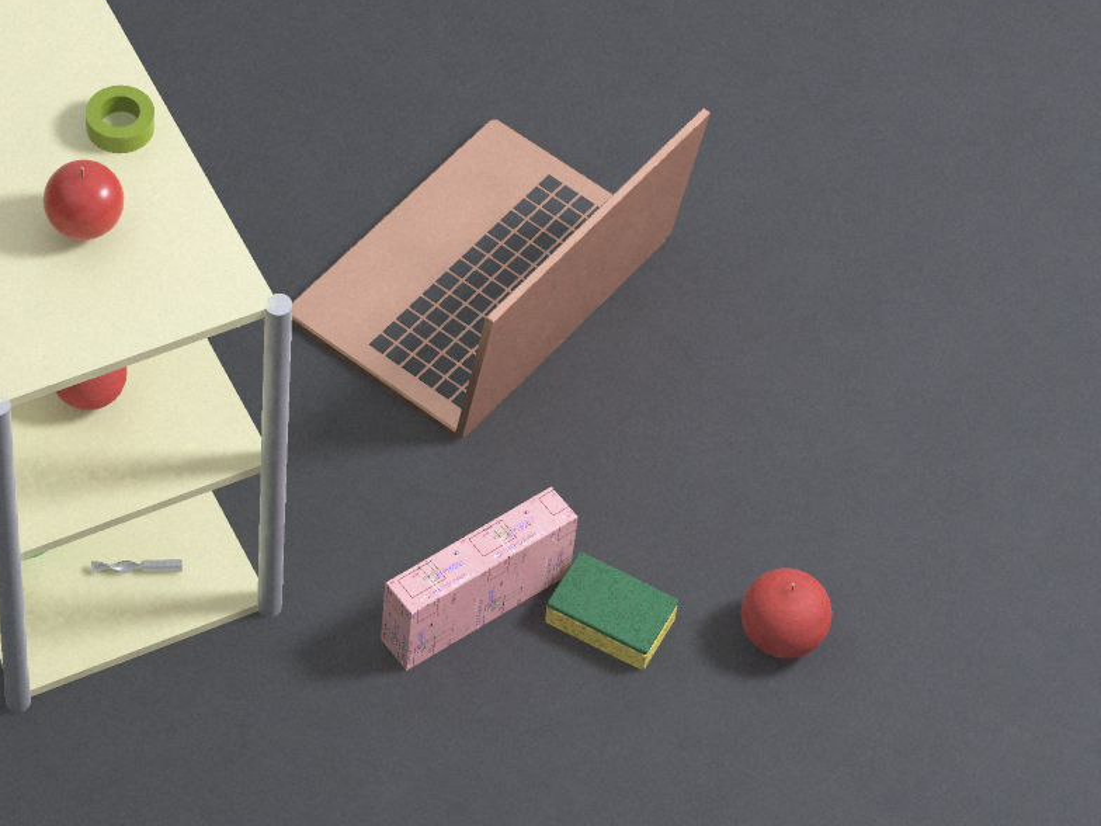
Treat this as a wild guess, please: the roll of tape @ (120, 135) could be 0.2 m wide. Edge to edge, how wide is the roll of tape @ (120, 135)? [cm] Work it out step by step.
Depth: about 286.1 cm
Opposite edges: (86, 119), (153, 119)
Size in the image = 153 - 86 = 67 px
Focal length: about 3630 px
Physical size = depth * size in the image / focal length = 286.1 * 67 / 3630 = 5.3 cm
